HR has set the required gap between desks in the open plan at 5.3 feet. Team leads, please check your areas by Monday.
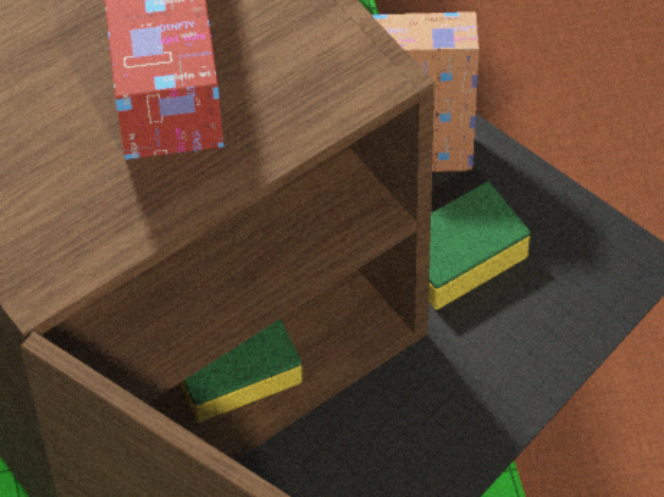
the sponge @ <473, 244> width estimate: 0.3 feet
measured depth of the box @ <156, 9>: 5.5 feet
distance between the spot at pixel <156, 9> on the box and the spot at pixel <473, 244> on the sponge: 1.5 feet
